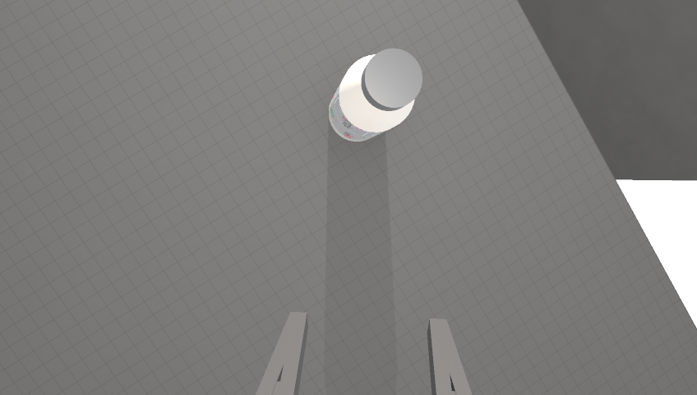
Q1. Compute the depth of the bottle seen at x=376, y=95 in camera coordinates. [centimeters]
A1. Looks like 24.6 centimeters.

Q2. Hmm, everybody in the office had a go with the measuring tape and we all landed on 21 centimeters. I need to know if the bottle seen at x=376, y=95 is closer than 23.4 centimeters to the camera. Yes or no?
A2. yes

